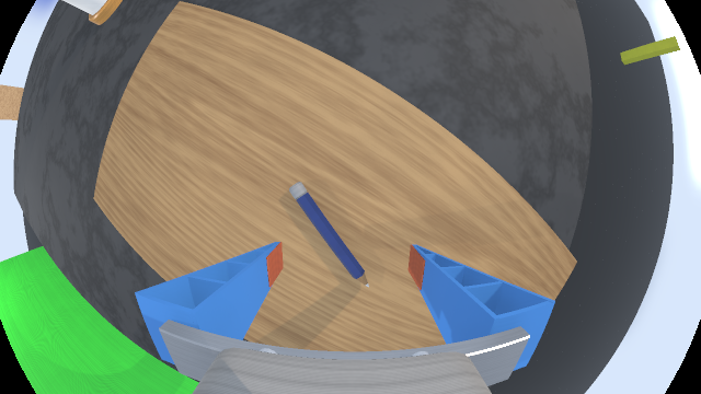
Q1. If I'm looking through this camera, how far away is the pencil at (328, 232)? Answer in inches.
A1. Approximately 5.9 inches.

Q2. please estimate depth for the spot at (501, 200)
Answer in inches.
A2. Approximately 6.3 inches.

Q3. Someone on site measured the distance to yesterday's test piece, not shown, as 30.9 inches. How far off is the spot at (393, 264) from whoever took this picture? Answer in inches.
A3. Approximately 6.4 inches.

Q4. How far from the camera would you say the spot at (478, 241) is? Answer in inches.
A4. Approximately 6.4 inches.

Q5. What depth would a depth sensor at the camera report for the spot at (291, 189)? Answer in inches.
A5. Approximately 5.7 inches.

